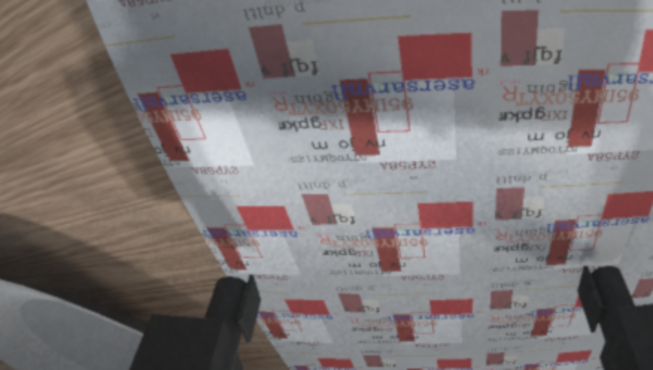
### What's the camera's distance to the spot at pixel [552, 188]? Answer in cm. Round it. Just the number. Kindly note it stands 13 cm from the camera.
13

